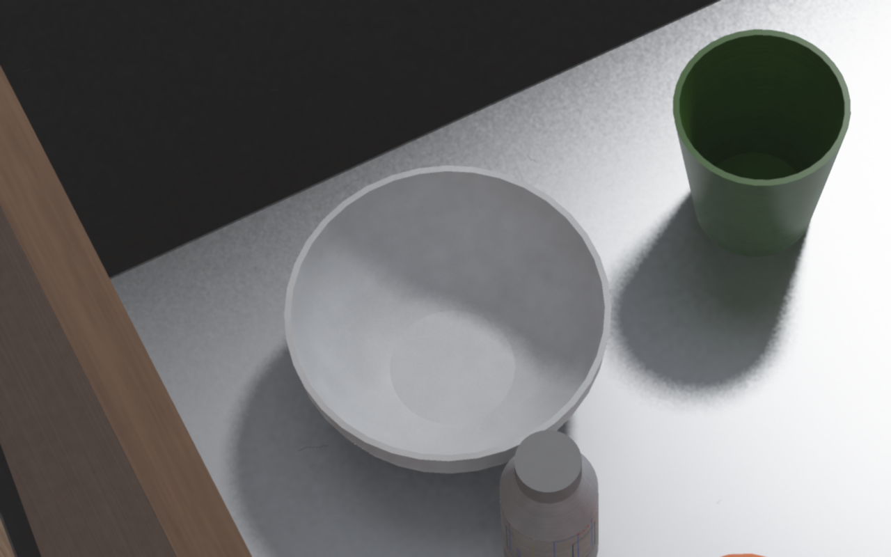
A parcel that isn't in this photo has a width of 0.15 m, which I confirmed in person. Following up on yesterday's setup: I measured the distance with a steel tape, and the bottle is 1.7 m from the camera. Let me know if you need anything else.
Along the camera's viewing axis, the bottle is 1.7 m out.
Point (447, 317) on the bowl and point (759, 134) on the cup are 0.18 m apart.
